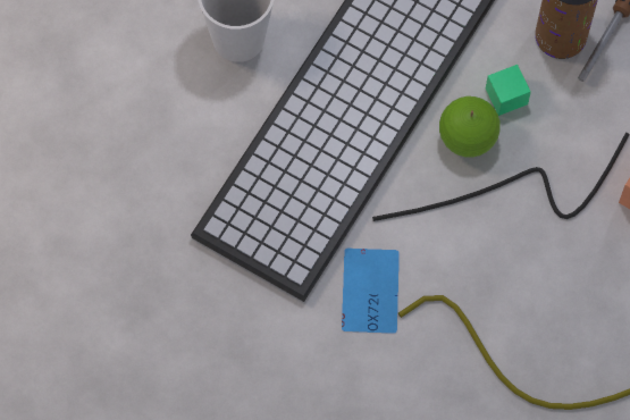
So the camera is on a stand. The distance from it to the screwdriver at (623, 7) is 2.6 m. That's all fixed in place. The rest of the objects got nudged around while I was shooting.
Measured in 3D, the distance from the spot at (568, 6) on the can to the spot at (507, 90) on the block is 0.13 m.
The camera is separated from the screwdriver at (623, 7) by 2.6 m.
